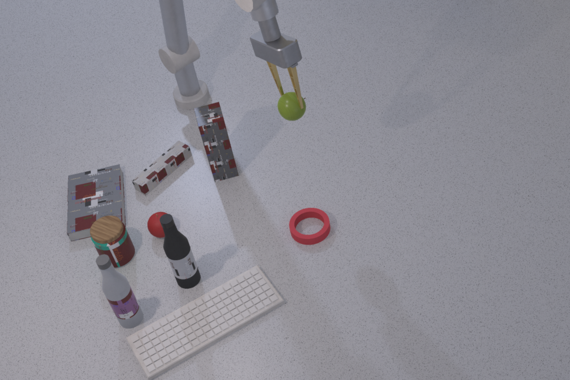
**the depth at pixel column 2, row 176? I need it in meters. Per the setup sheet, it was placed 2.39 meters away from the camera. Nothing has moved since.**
2.39 meters

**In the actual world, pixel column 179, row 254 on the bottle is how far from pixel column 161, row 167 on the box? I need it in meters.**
about 0.41 meters

